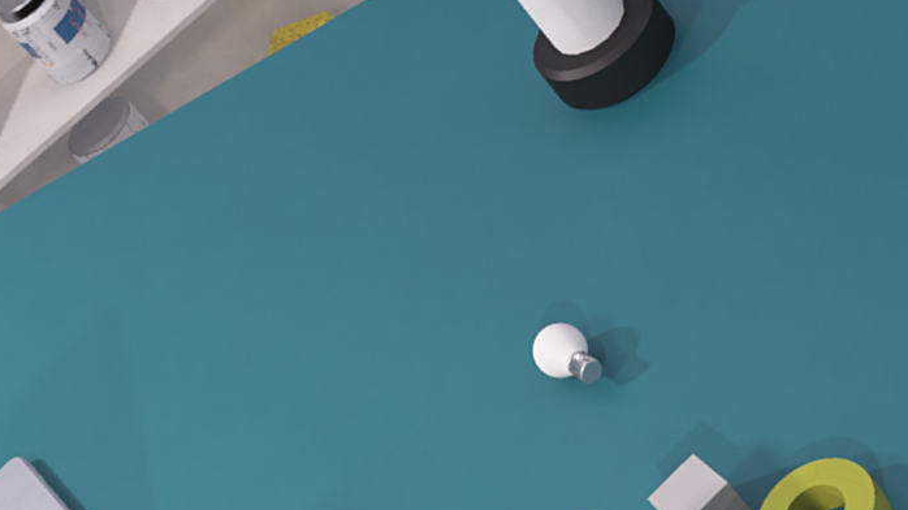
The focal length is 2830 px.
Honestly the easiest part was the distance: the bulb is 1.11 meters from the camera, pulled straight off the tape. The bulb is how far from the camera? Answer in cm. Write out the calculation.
Depth ≈ 111.0 cm (as stated)
There's nothing to calculate: the depth is 111.0 cm.
